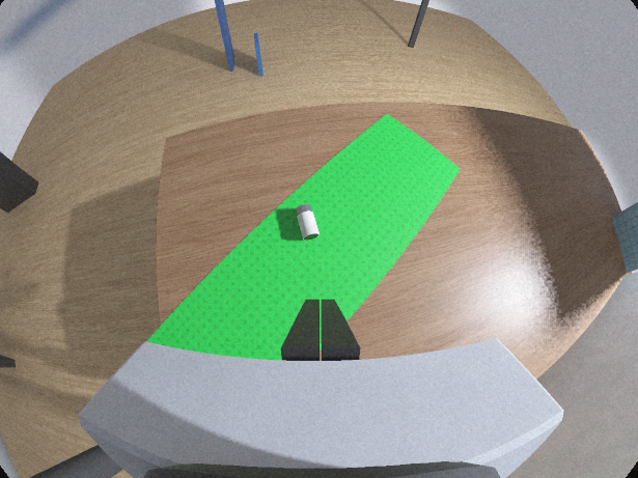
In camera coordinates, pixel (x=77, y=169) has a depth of 1366 millimetres.
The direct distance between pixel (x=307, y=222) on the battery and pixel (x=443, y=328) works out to 280 millimetres.
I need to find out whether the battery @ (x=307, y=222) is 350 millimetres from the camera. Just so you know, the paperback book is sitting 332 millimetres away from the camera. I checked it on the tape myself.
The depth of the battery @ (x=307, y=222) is 363 millimetres.
